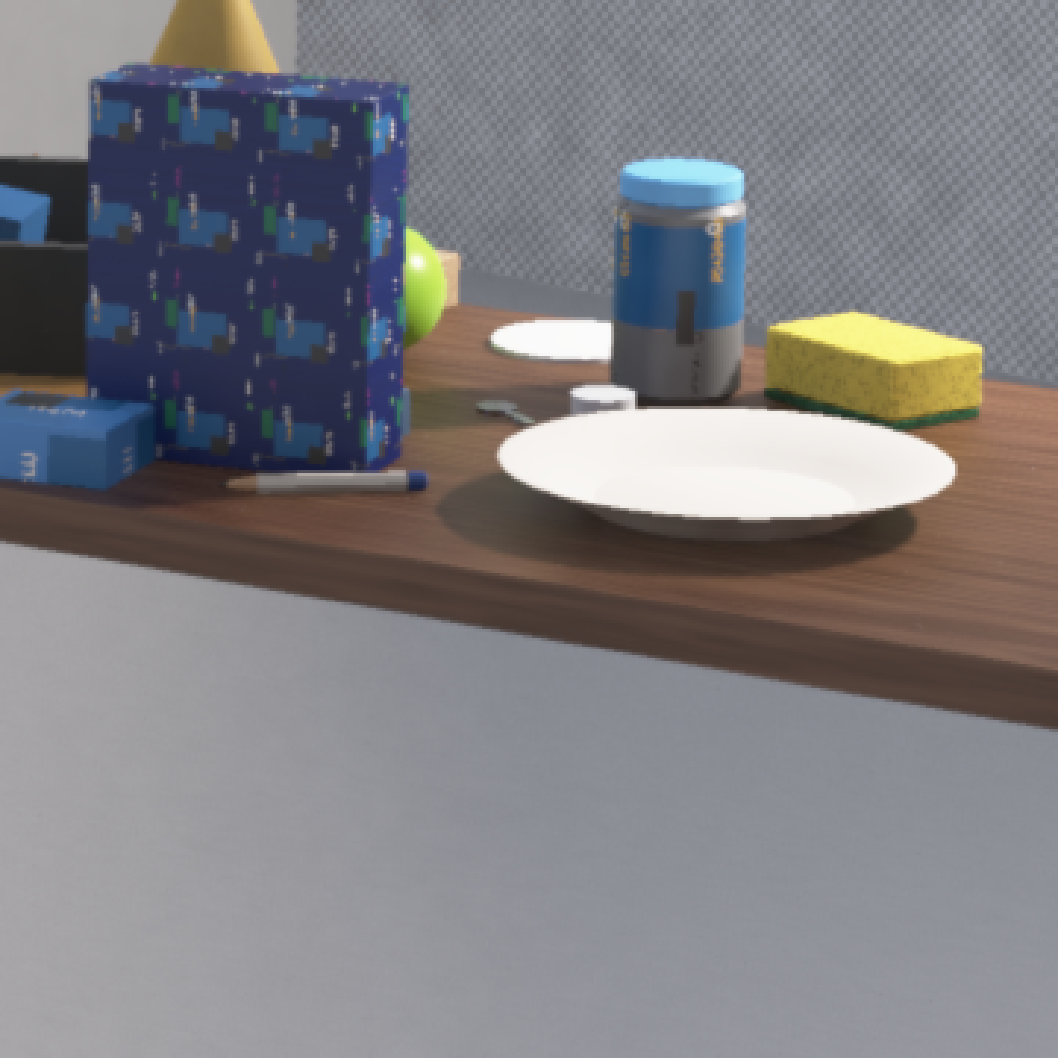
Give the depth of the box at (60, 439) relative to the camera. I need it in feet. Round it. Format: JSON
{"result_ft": 10}

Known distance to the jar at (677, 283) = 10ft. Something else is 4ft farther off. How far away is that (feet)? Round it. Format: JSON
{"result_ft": 14}

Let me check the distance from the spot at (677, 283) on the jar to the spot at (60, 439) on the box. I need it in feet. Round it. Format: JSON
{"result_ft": 1}

